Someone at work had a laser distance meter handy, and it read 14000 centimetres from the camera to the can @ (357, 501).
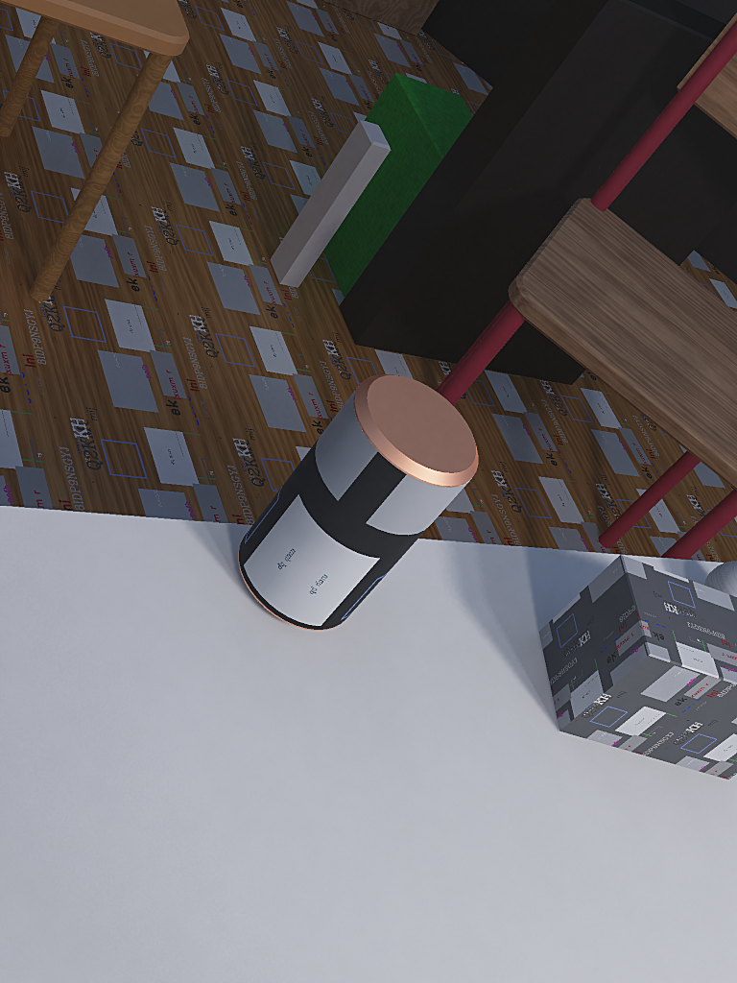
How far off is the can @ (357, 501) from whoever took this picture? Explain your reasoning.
14000 centimetres can't be right, so I'll go by the picture.
Physical size: about 6.4 cm
Endpoints: (304, 458), (407, 550)
Size in the image = sqrt((407 - 304)^2 + (550 - 458)^2) = 138 px
Focal length: about 1310 px
Distance from the camera = focal length * physical size / size in the image = 1310 * 6.4 / 138 = 60.8 cm
